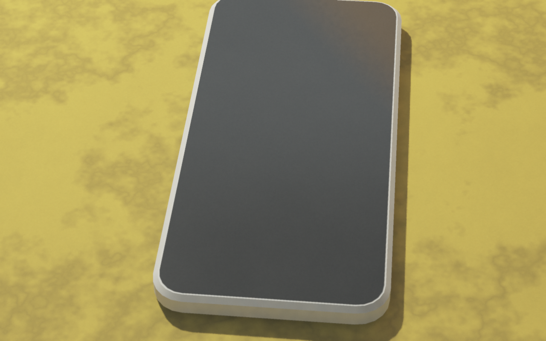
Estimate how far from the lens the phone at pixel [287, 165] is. roughly 0.388 m
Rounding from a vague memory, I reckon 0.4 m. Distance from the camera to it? roughly 0.388 m
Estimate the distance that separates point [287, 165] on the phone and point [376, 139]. roughly 0.031 m
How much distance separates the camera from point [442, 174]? roughly 0.395 m
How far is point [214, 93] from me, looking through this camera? roughly 0.412 m
